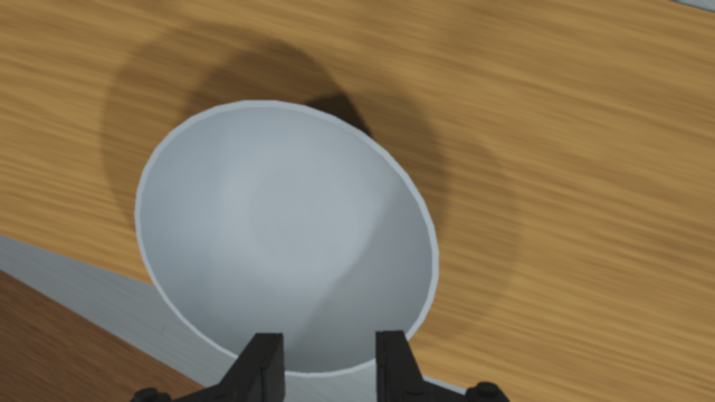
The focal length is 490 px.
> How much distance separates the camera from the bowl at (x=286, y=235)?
Around 29.8 cm
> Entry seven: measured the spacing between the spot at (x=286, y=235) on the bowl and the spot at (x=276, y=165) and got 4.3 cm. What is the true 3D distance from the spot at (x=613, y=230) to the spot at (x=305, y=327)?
Around 17.7 cm
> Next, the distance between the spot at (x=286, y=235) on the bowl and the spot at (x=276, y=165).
4.3 cm
